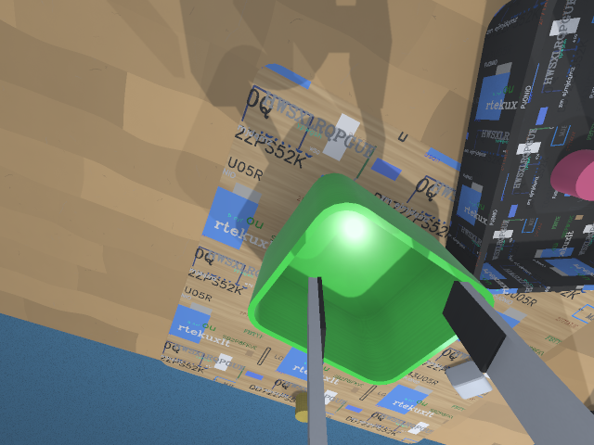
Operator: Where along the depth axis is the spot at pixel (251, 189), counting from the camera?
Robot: 211 millimeters
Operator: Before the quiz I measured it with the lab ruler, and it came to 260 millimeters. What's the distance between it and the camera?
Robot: 260 millimeters
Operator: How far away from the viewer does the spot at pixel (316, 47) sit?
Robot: 204 millimeters
